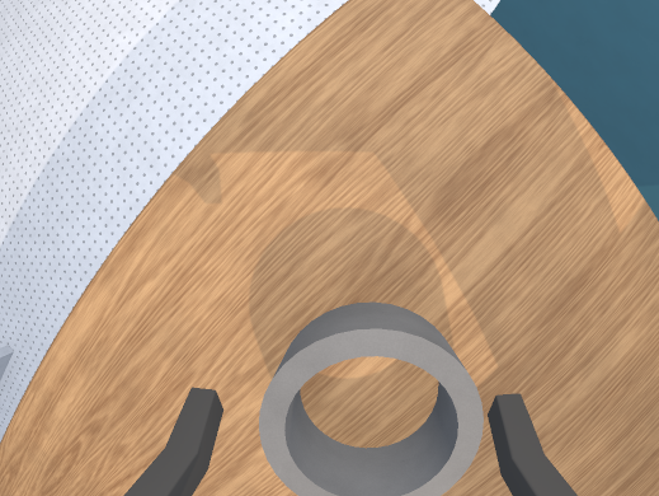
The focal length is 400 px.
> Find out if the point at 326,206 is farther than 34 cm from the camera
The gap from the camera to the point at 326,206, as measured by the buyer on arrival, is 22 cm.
No
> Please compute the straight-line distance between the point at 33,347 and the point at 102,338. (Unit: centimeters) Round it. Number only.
133
